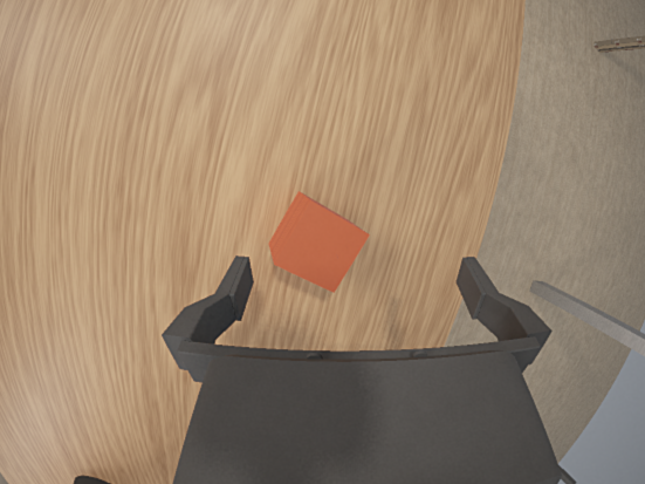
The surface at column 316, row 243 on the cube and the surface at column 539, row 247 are 150.5 cm apart.
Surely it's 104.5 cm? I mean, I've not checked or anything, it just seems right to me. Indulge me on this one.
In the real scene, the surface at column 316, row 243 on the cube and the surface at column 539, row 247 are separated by 150.5 cm, point to point.
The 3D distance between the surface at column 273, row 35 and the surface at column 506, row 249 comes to 133 cm.
